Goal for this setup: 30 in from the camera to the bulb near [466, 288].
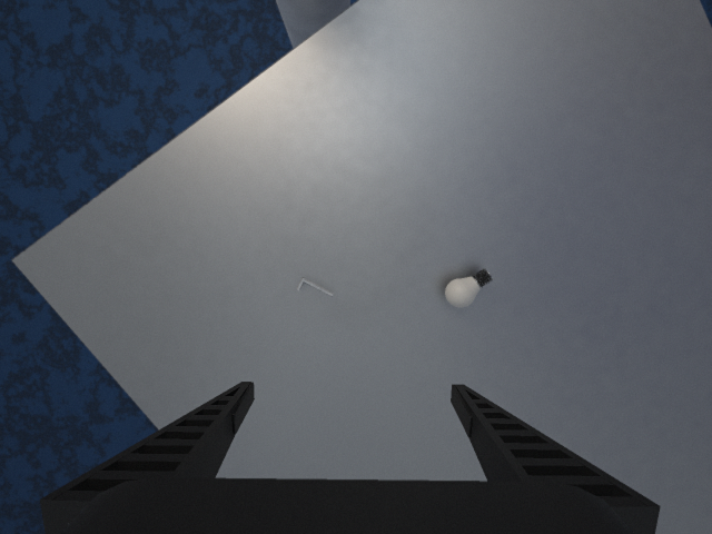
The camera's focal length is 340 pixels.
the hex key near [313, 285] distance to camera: 14.9 in
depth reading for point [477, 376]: 15.9 in
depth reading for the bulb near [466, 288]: 14 in
